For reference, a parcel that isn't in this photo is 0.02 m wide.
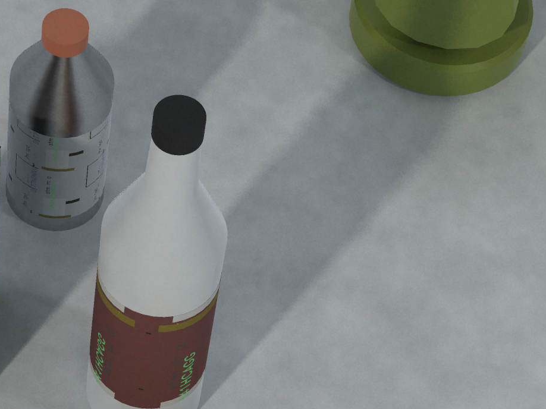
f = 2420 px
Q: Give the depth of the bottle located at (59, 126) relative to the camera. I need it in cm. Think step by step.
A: Physical size: about 6.7 cm
Opposite edges: (8, 117), (110, 122)
Size in the image = sqrt((110 - 8)^2 + (122 - 117)^2) = 102 px
Distance from the camera = focal length * physical size / size in the image = 2420 * 6.7 / 102 = 159.0 cm
